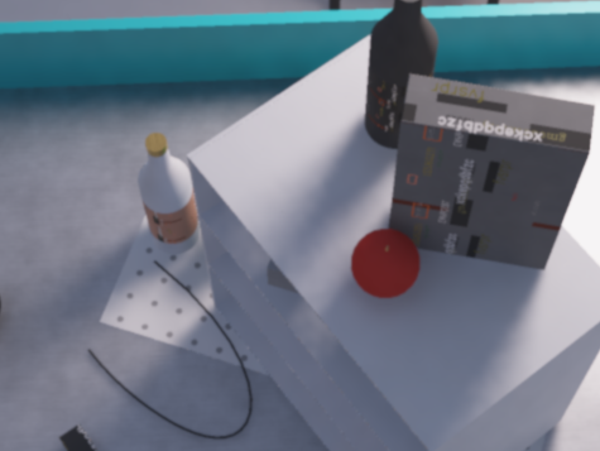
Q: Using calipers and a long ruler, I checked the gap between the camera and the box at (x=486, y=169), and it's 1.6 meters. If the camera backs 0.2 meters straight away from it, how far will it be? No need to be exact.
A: 1.8 meters
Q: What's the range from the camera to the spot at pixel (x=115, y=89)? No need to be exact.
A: Roughly 2.6 meters
